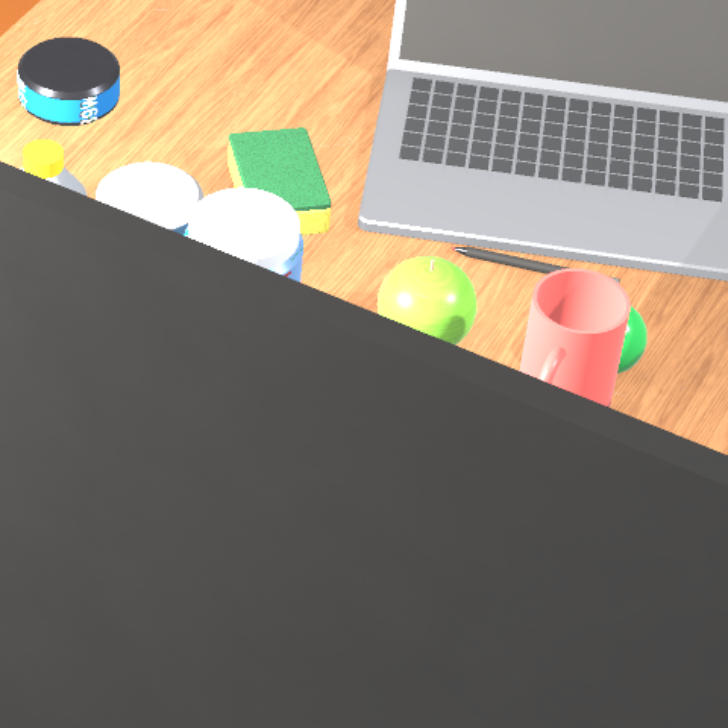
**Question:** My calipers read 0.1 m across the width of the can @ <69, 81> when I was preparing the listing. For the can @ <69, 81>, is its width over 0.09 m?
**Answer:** Yep

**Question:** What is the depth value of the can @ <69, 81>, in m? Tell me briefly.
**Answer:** The can @ <69, 81> has a depth from the camera of 2.51 m.

